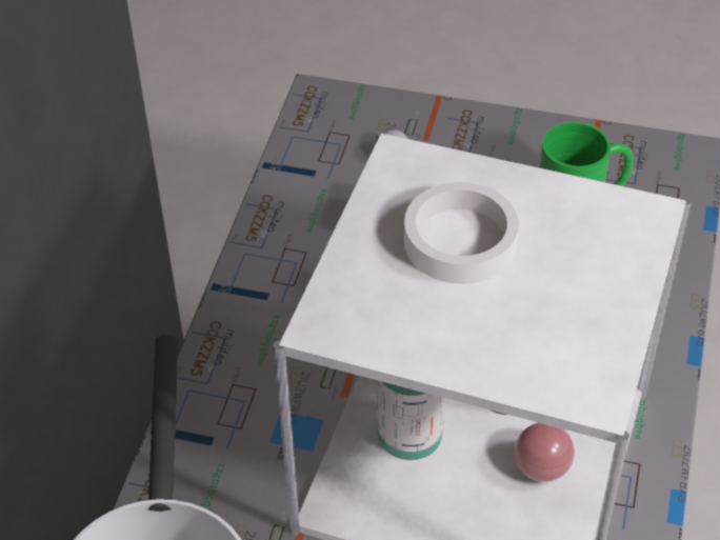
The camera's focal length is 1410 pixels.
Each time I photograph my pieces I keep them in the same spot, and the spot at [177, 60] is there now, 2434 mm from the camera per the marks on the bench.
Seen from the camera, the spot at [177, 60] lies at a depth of 2434 mm.
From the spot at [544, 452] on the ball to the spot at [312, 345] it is 248 mm.
